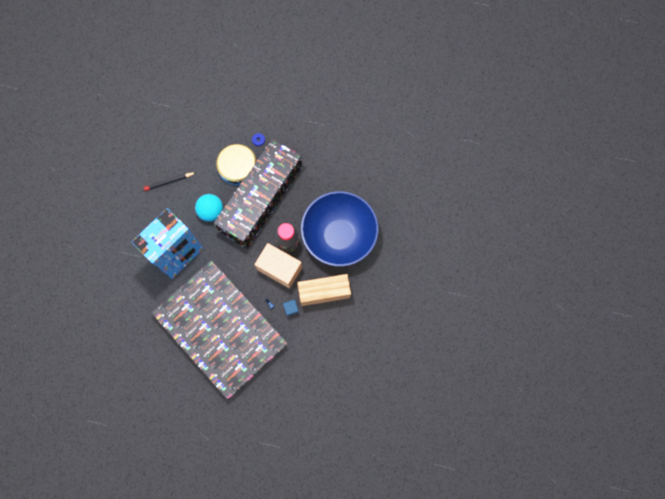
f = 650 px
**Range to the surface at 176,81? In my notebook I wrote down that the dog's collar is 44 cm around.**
approximately 146 cm

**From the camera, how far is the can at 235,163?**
approximately 138 cm

